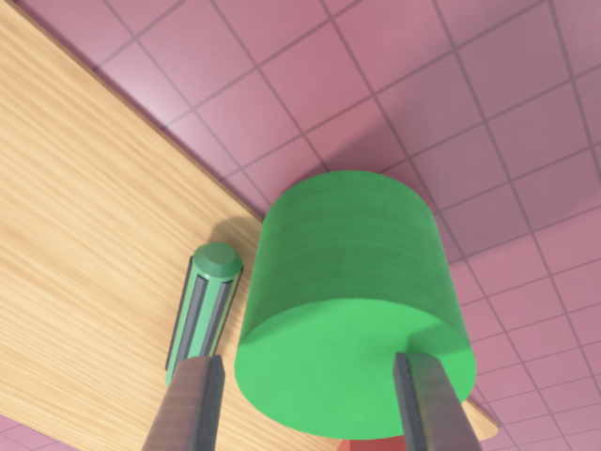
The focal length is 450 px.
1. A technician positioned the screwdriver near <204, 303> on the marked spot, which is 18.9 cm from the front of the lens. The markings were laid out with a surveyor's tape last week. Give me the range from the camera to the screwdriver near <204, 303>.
18.9 cm
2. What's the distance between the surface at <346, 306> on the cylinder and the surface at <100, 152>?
11.3 cm
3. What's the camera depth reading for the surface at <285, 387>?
14.6 cm
